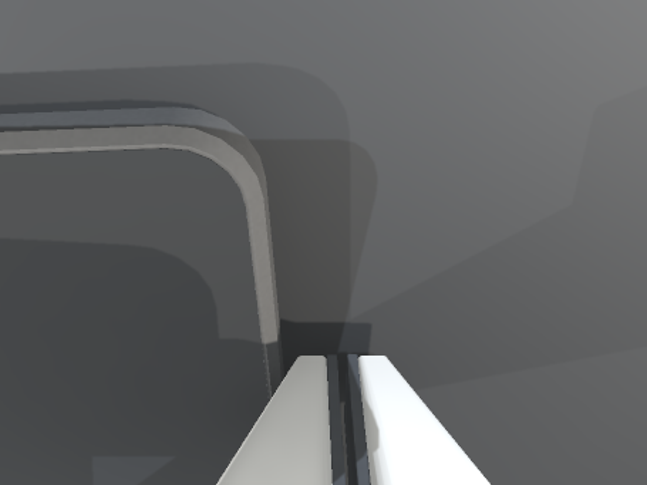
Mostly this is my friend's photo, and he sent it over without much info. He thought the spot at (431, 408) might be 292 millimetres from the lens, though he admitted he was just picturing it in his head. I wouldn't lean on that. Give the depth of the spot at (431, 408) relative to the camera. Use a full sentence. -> Relative to the camera, the spot at (431, 408) sits at a depth of 106 millimetres.
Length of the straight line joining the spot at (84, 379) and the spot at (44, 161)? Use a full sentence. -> Between the spot at (84, 379) and the spot at (44, 161), the distance is 35 millimetres.
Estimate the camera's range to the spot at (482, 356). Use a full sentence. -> The distance from the camera to the spot at (482, 356) is 99 millimetres.
